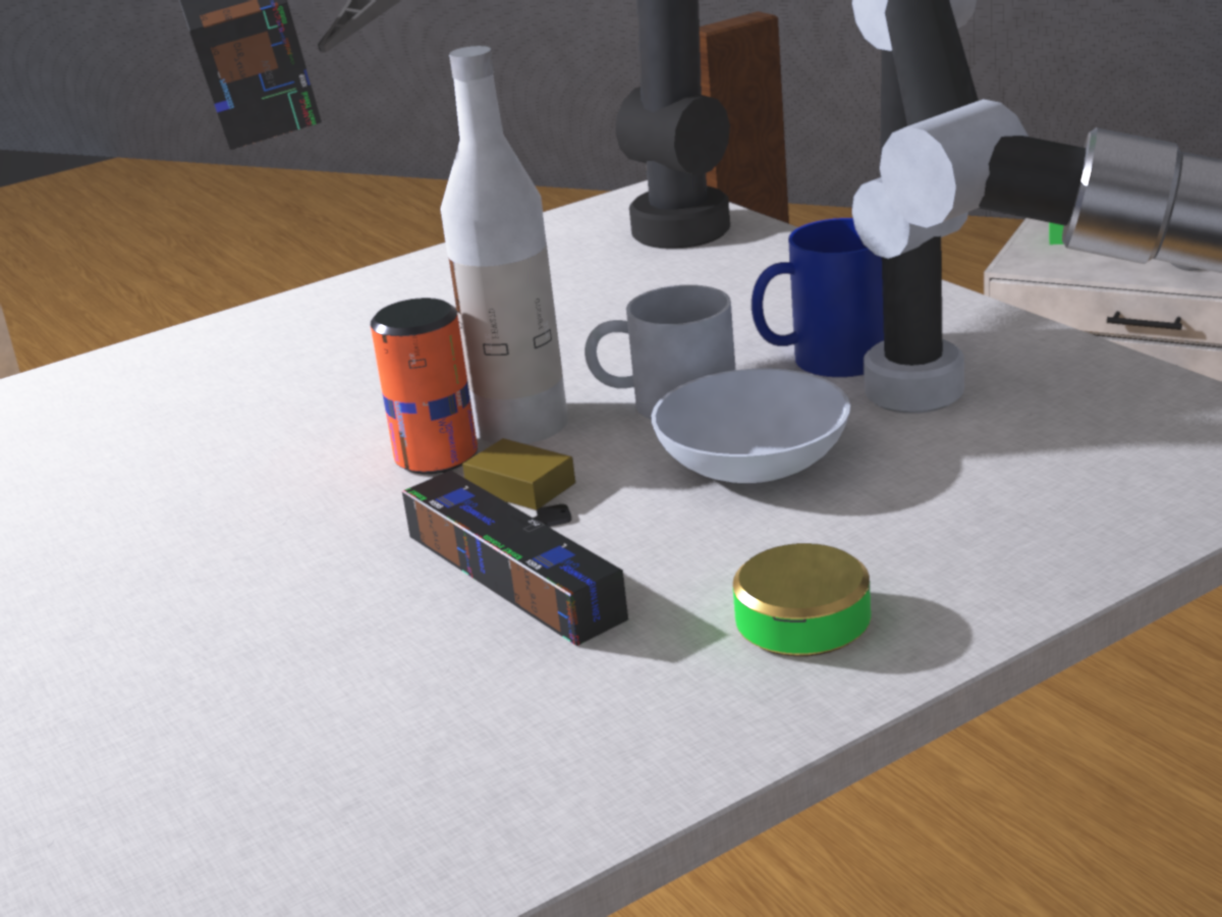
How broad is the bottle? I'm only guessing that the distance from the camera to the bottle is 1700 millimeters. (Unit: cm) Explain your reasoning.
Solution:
Distance from the camera ~ 128.0 cm
Endpoints: (447, 252), (545, 238)
Span in pixels = sqrt((545 - 447)**2 + (252 - 238)**2) = 99 px
Focal length ~ 1700 px
Actual span = distance from the camera * span in pixels / focal length = 128.0 * 99 / 1700 = 7.5 cm
